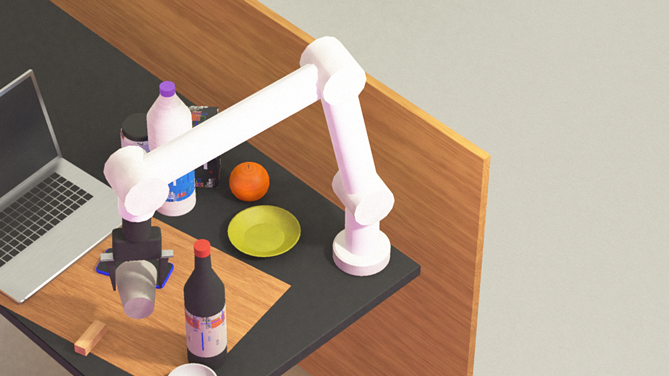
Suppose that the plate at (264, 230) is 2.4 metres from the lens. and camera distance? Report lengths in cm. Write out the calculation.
Distance ≈ 240.0 cm, as given
So the depth is 240.0 cm.
